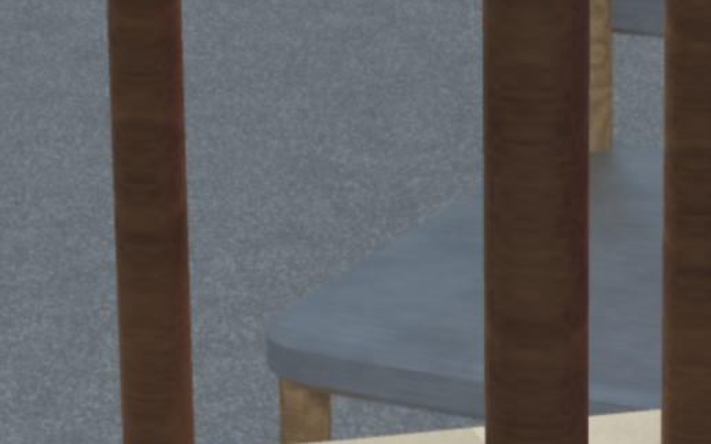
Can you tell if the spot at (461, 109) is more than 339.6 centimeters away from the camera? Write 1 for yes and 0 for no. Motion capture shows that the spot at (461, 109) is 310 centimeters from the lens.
0
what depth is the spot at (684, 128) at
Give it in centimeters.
Depth: 32 centimeters.
